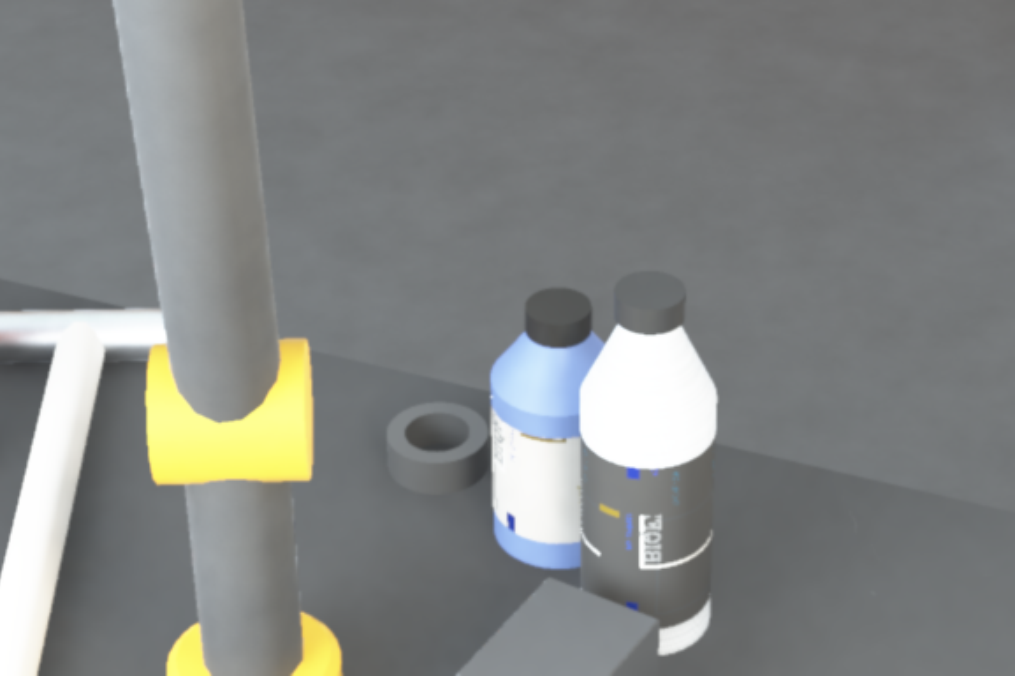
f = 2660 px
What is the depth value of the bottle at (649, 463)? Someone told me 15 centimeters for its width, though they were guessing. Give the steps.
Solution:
Physical size ≈ 5.7 cm
Opposite edges: (581, 462), (713, 462)
Apparent size = 713 - 581 = 132 px
Depth = focal length * physical size / apparent size = 2660 * 5.7 / 132 = 114.9 cm
